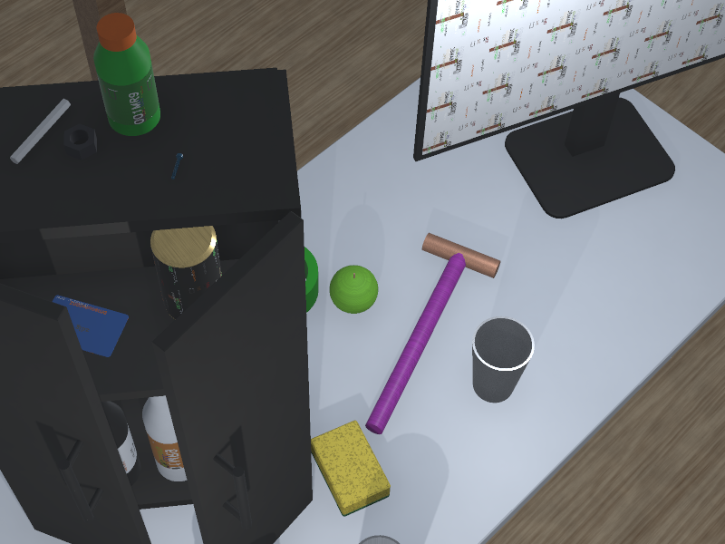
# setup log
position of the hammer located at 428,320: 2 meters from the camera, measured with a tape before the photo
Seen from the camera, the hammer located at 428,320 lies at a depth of 2 meters.
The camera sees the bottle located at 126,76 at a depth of 1.2 meters.
